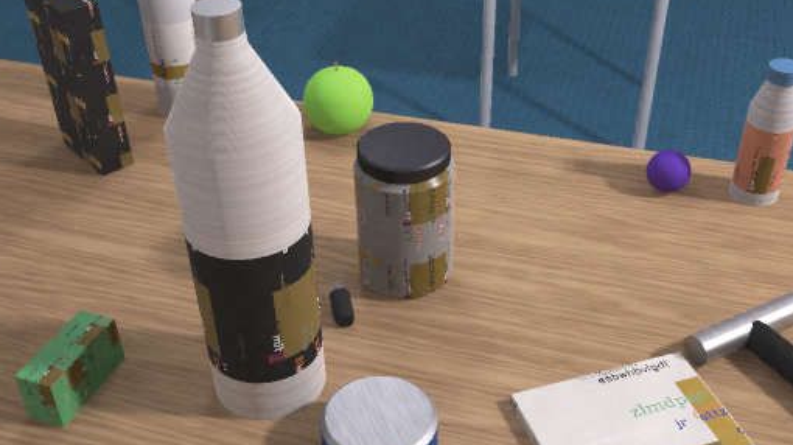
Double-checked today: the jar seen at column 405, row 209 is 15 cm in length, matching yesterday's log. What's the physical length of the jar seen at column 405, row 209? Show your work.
Real size = 15.0 cm, as given
So the length is 15.0 cm.
